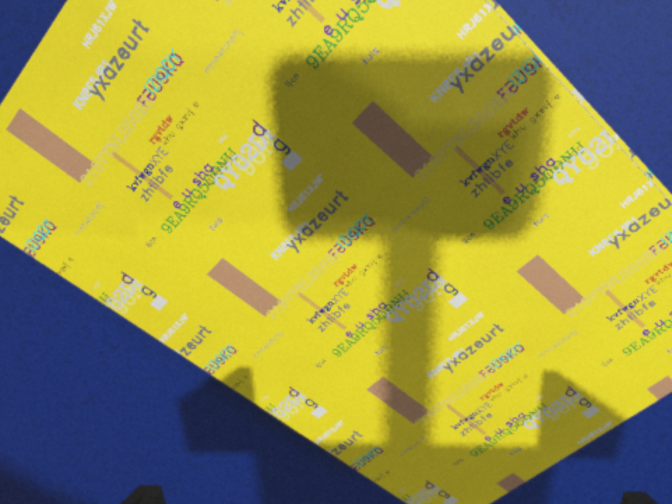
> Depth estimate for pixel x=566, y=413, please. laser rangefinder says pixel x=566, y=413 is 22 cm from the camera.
22 cm
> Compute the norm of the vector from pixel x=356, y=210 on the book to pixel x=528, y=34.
approximately 7.2 cm
